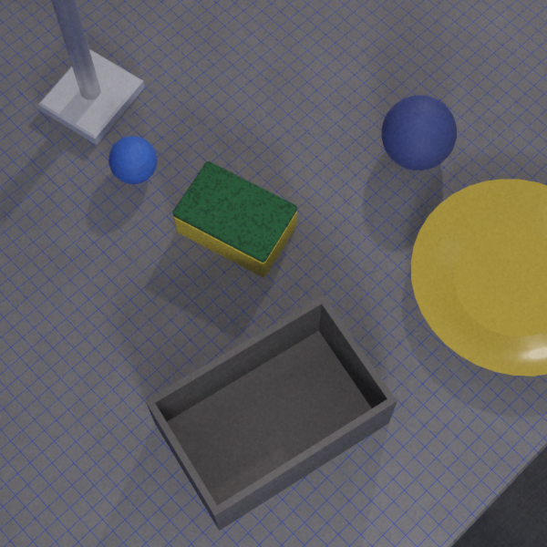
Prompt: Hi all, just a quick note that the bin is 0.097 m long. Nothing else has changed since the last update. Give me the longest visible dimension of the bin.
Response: 0.097 m

